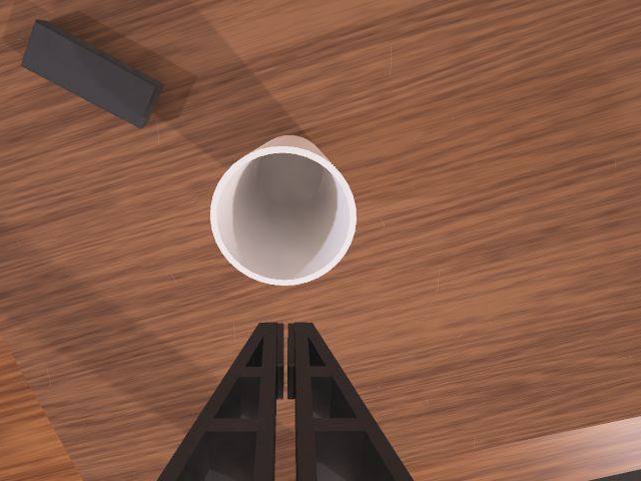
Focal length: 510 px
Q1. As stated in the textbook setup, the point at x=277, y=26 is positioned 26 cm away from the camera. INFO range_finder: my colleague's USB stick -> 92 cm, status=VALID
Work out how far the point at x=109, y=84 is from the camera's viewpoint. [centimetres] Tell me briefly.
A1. 25.5 centimeters.

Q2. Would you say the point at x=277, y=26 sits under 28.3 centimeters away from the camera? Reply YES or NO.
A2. YES.

